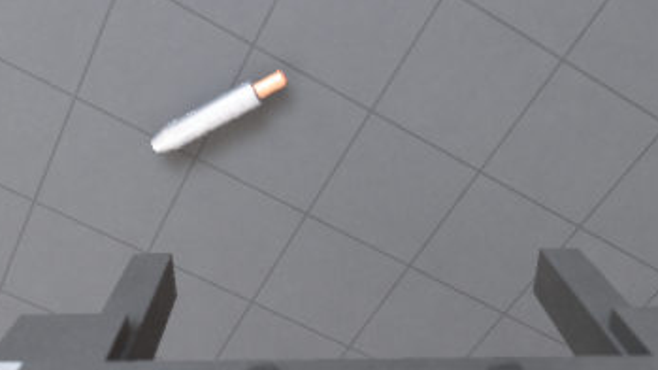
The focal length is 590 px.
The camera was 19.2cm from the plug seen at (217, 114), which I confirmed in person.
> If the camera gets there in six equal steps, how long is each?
3.2cm
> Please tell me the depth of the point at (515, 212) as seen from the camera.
roughly 21.9cm
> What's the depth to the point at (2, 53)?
roughly 19.2cm
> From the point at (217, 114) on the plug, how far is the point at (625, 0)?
roughly 13.4cm
